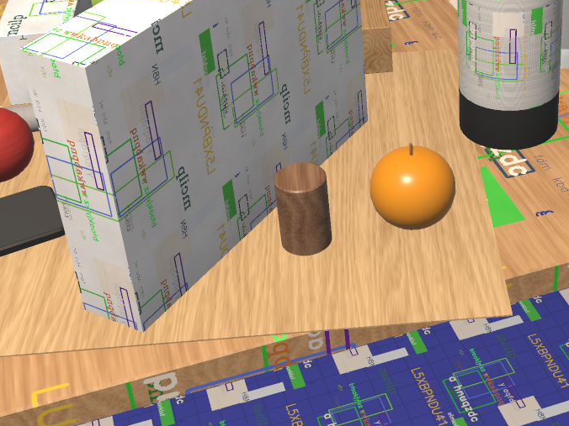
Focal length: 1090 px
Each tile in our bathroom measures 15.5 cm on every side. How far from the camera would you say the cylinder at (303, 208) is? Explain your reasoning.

Real size: about 3.8 cm
Endpoints: (277, 211), (328, 206)
Size in pixels = sqrt((328 - 277)^2 + (211 - 206)^2) = 51 px
Distance from the camera = focal length * real size / size in pixels = 1090 * 3.8 / 51 = 81.2 cm
